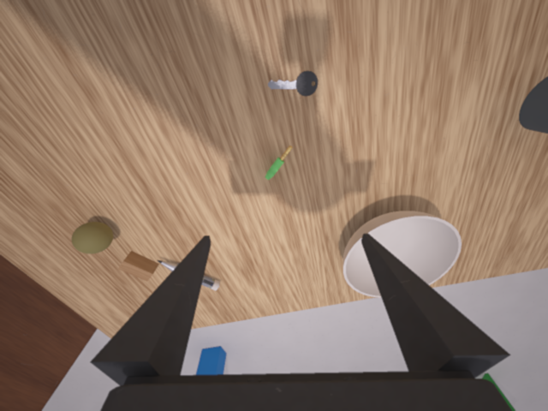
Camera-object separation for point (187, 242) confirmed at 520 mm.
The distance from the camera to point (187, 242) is 520 mm.
